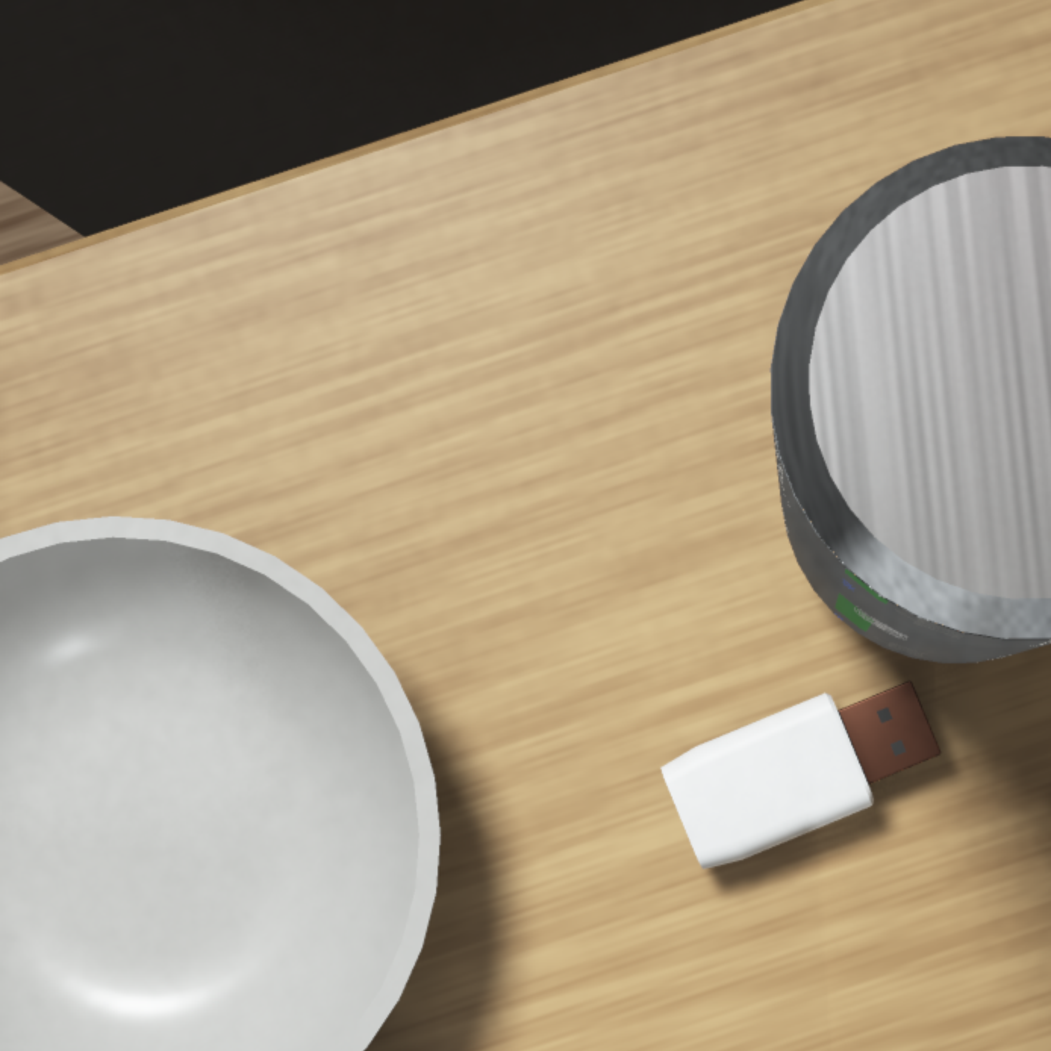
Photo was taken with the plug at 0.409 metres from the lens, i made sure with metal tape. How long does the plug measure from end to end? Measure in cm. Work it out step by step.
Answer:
Distance = 40.9 cm (given)
Endpoints: (682, 818), (925, 717)
Size in the image = sqrt((925 - 682)^2 + (818 - 717)^2) = 263 px
Focal length: about 2690 px
True size = distance * size in the image / focal length = 40.9 * 263 / 2690 = 4.0 cm
